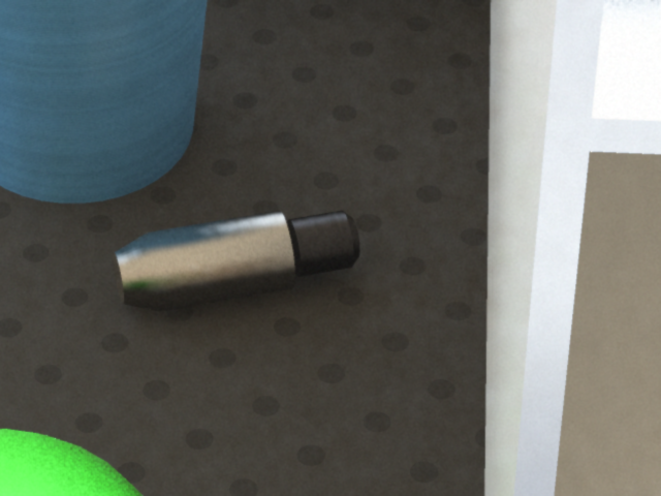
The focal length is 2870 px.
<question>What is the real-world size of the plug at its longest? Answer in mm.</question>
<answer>Approximately 48 millimeters.</answer>
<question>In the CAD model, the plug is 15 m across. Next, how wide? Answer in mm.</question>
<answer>15 m can't be right. It looks like about 15 millimeters.</answer>
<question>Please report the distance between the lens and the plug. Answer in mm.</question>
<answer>Approximately 550 millimeters.</answer>
